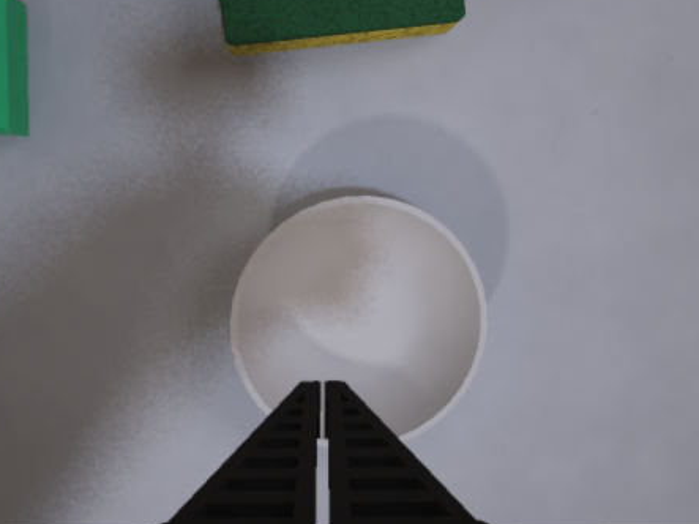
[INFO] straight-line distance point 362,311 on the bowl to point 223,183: 0.09 metres
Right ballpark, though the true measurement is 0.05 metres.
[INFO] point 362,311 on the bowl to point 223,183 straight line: 0.05 metres
